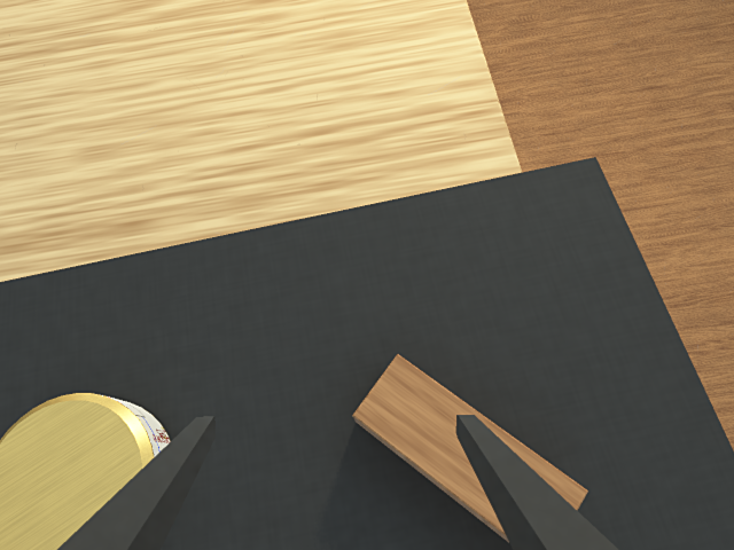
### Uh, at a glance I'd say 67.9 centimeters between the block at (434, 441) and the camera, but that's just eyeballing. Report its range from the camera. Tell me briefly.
Looks like 22.7 centimeters.

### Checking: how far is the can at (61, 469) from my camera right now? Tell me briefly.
Depth: 22.4 centimeters.

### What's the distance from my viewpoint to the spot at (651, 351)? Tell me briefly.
Somewhere near 27.3 centimeters.

